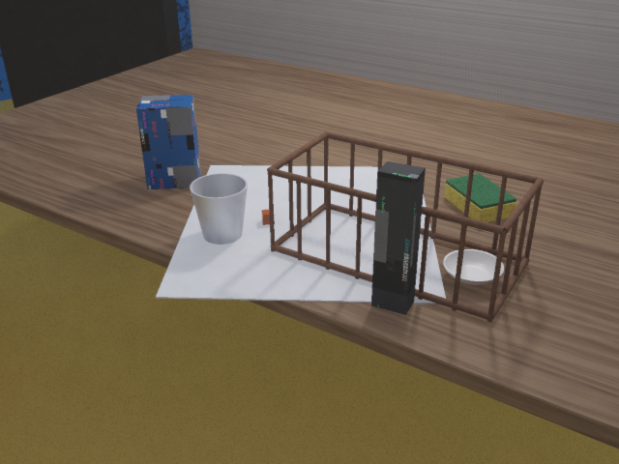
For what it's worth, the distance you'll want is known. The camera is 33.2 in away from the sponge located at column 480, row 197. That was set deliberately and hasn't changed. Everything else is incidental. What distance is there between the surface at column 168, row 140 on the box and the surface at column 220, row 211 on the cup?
7.2 in
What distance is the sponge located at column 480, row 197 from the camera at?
33.2 in
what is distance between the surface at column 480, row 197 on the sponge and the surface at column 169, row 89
27.8 in
